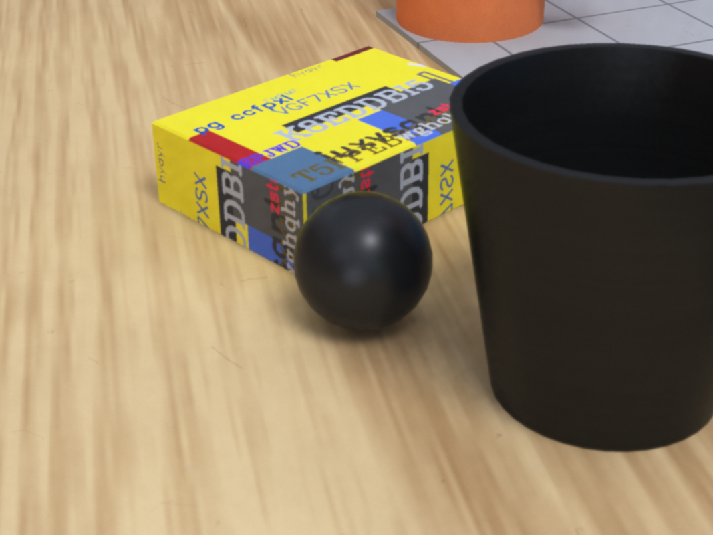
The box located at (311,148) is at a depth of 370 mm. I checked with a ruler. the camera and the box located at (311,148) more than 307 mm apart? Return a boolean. true
